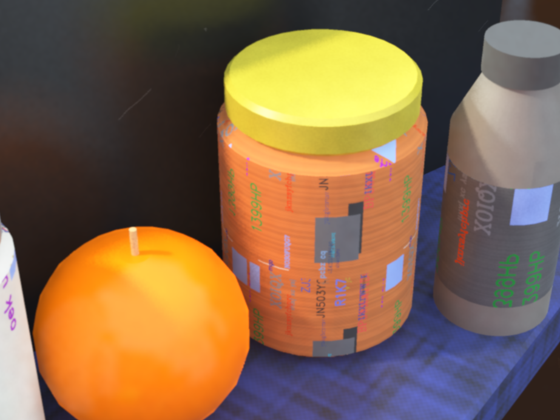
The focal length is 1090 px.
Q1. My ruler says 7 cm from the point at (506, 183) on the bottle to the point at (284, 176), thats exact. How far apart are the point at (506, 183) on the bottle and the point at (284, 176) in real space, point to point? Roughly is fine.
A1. 7 cm

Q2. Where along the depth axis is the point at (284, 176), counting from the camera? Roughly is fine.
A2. roughly 31 cm

